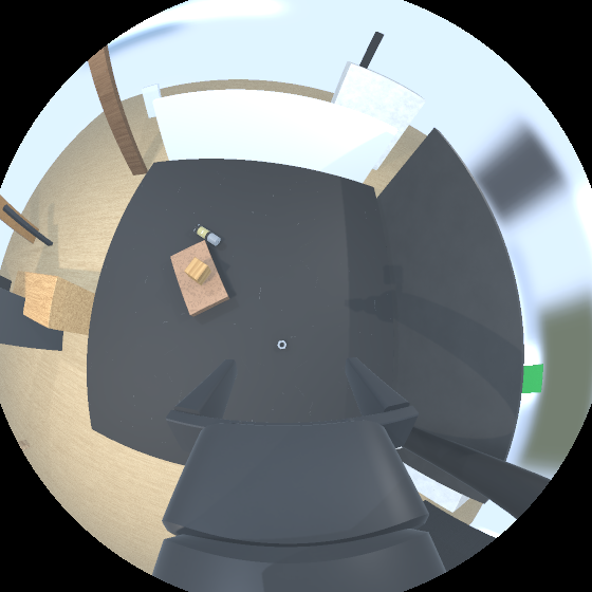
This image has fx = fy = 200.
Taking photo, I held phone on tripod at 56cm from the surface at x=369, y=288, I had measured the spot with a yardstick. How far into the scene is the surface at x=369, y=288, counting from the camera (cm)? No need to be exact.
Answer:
56
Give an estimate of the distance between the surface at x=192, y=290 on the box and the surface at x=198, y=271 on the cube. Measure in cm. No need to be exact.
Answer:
6
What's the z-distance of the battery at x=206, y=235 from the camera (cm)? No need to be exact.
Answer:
47
